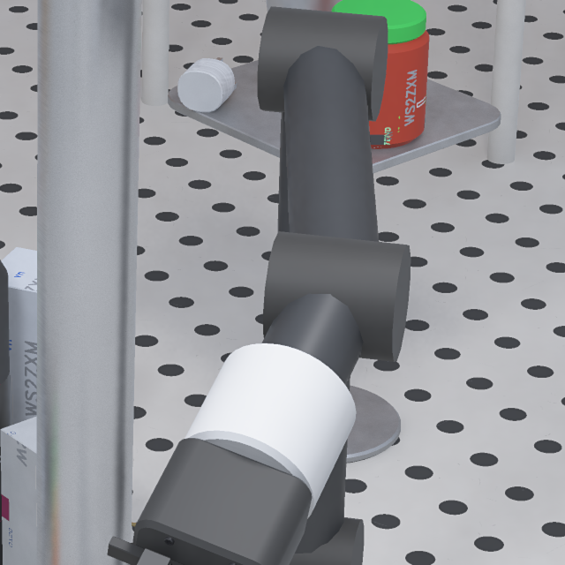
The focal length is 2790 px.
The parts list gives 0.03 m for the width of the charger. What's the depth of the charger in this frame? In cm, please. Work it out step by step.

Physical span: about 3.0 cm (given)
Opposite edges: (184, 105), (227, 65)
Apparent span = sqrt((227 - 184)^2 + (105 - 65)^2) = 59 px
Distance = focal length * physical span / apparent span = 2790 * 3.0 / 59 = 141.9 cm
